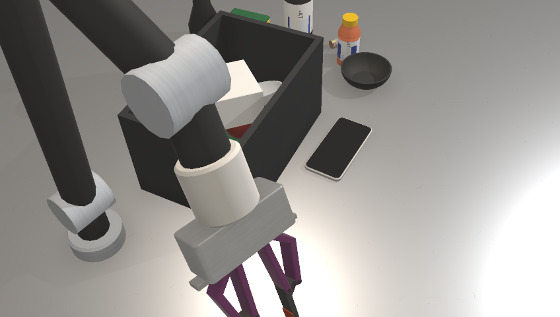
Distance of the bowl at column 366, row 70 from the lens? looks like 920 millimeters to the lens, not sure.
around 1162 millimeters
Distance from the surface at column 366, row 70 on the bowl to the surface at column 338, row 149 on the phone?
around 232 millimeters
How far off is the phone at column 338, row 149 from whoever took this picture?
around 1012 millimeters
